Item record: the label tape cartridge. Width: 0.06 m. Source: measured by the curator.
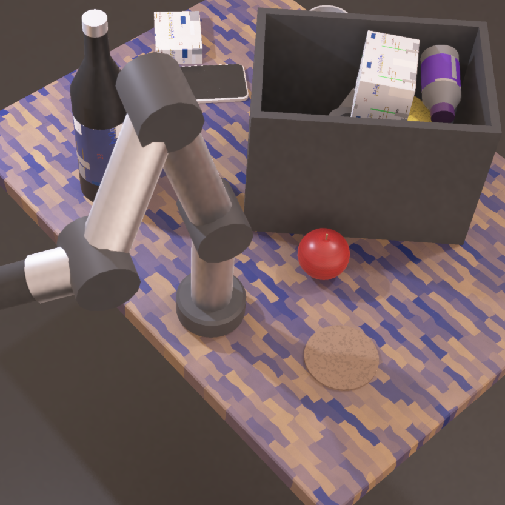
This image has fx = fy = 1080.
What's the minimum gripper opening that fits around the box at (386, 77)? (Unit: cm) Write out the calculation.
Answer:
Distance from the camera ≈ 132.3 cm
Endpoints: (358, 73), (415, 83)
Apparent size = √((415 − 358)² + (83 − 73)²) = 58 px
True size = distance from the camera × apparent size ÷ focal length = 132.3 × 58 ÷ 1080 = 7.1 cm
